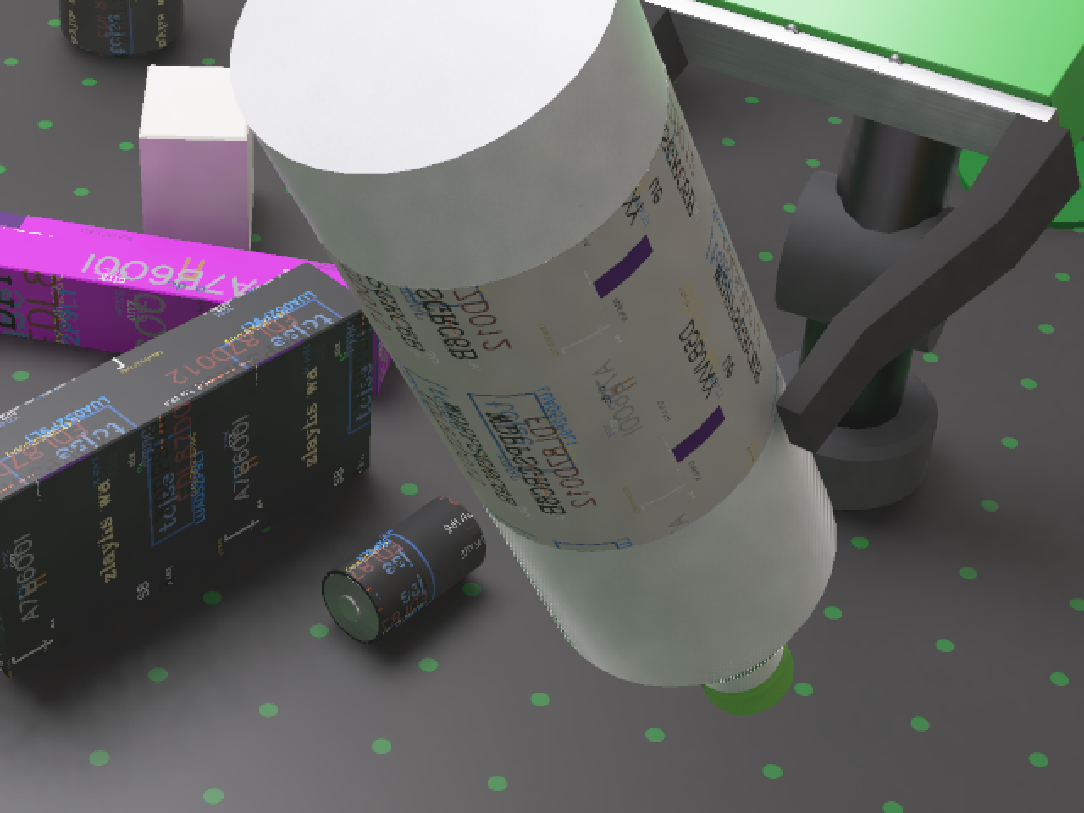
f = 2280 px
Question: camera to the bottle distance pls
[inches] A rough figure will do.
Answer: about 20 inches

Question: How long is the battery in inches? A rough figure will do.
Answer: about 3 inches

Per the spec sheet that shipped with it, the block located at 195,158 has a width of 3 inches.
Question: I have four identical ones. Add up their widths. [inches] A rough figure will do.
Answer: 12 inches

